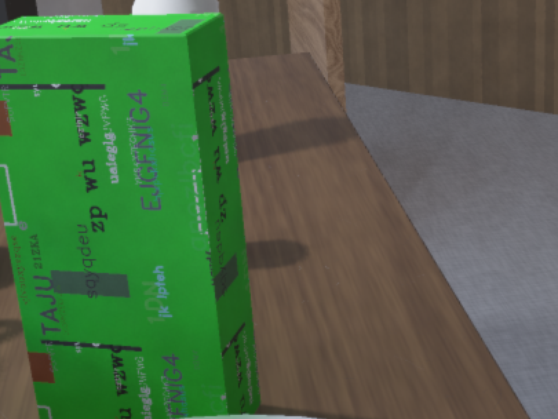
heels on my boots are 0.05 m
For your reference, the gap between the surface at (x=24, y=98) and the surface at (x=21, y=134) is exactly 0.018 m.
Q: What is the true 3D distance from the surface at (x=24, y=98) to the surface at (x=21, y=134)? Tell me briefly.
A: From what you told me, 0.018 m.
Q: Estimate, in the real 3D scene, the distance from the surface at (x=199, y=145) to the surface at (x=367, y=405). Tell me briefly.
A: It comes to 0.179 m.
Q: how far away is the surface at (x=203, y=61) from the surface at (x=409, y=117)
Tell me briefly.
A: It comes to 3.241 m.
